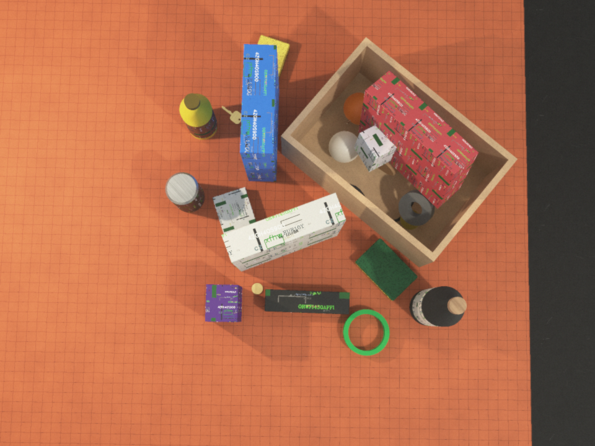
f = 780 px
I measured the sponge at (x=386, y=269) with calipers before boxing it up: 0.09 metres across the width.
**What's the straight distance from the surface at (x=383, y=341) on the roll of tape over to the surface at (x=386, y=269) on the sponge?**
approximately 0.18 metres

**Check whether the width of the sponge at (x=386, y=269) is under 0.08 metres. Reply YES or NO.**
NO

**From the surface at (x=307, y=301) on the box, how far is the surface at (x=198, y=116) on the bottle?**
approximately 0.52 metres

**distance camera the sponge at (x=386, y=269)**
approximately 1.93 metres

